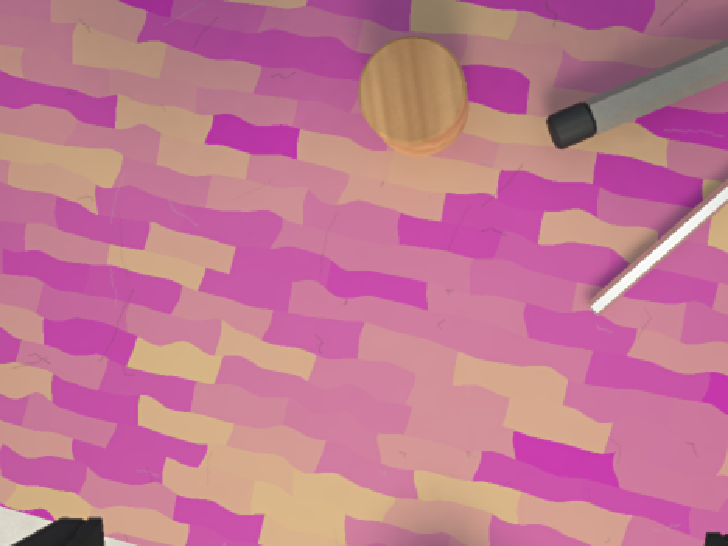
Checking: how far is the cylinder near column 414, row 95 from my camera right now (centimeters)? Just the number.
17.6
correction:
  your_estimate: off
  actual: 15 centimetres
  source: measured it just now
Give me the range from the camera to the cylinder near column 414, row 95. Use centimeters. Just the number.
15
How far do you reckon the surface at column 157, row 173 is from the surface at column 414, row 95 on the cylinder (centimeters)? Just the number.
7.2
